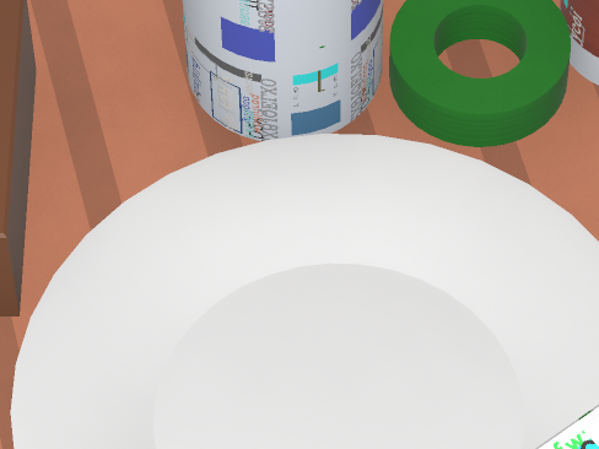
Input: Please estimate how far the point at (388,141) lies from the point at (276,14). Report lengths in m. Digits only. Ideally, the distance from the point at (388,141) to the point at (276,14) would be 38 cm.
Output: 0.071
